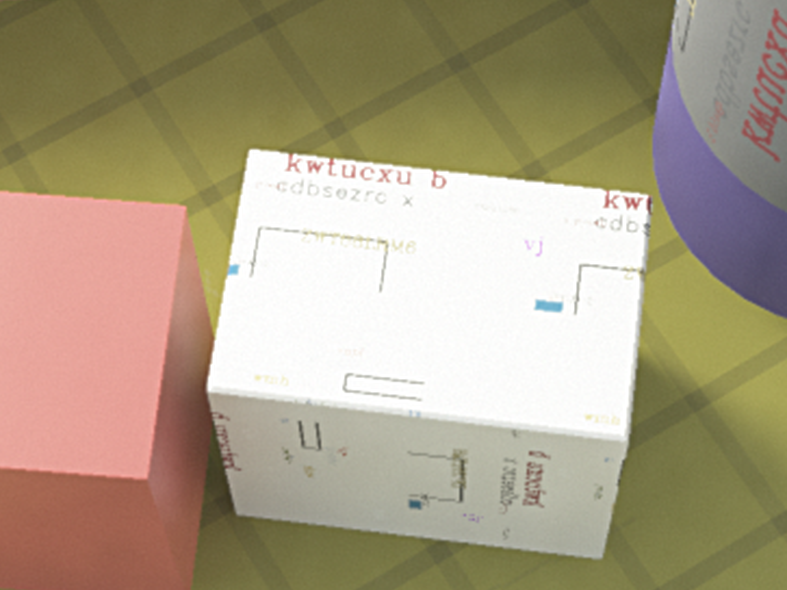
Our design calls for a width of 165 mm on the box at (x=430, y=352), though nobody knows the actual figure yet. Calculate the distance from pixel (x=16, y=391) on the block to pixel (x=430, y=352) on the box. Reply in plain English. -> My estimate is 65 mm.
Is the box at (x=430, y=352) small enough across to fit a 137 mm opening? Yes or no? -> yes
